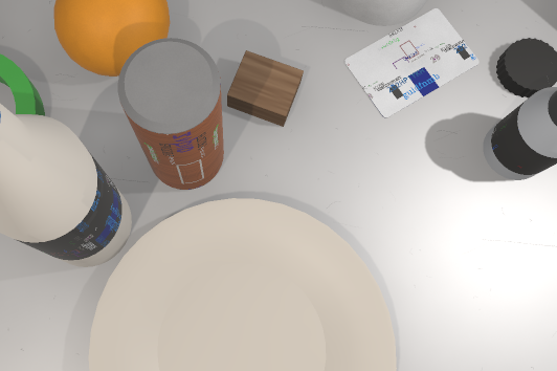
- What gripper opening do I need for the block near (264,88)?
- 4.4 centimetres.
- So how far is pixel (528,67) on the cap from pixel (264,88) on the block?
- 19 centimetres.
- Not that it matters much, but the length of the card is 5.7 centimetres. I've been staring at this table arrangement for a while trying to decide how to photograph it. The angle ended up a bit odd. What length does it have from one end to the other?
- 5.7 centimetres.
